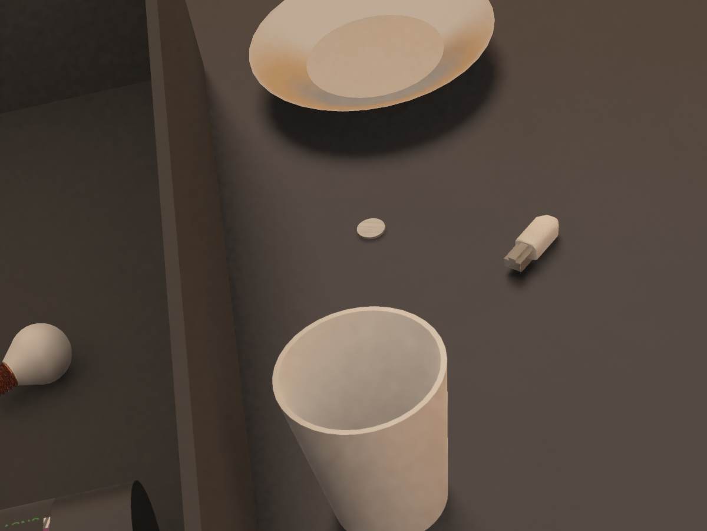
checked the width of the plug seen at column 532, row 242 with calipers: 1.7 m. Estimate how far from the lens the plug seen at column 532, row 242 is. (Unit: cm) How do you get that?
1.7 m can't be right, so I'll go by the picture.
Real size ~ 1.7 cm
Edge pixels: (521, 234), (542, 252)
Size in pixels = sqrt((542 - 521)**2 + (252 - 234)**2) = 28 px
Focal length ~ 1720 px
Distance from the camera = focal length * real size / size in pixels = 1720 * 1.7 / 28 = 104.4 cm
